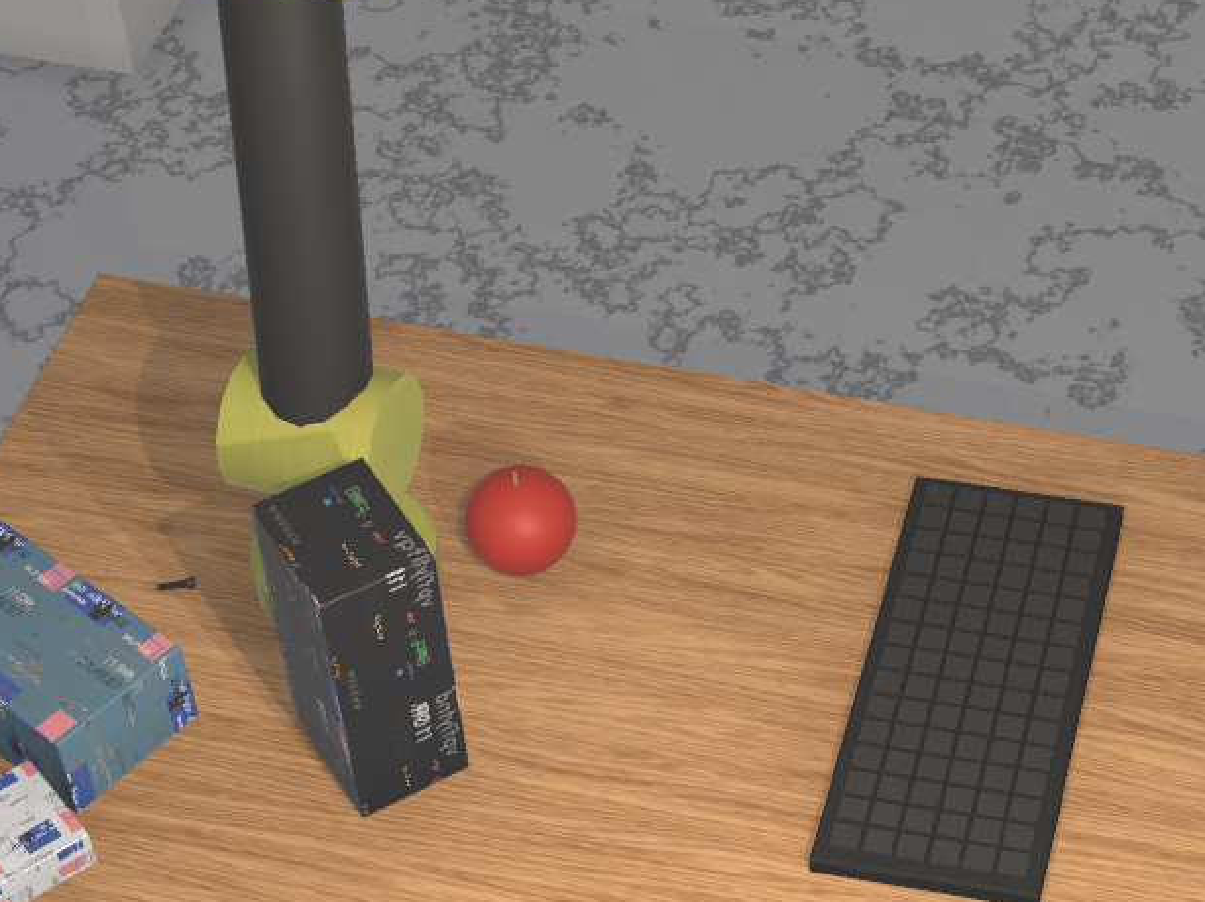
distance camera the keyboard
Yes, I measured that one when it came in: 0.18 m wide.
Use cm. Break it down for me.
True span ≈ 18.0 cm (given)
Opposite edges: (863, 666), (1080, 713)
Span in pixels = sqrt((1080 - 863)^2 + (713 - 666)^2) = 222 px
Focal length ≈ 3280 px
Depth = focal length * true span / span in pixels = 3280 * 18.0 / 222 = 265.9 cm
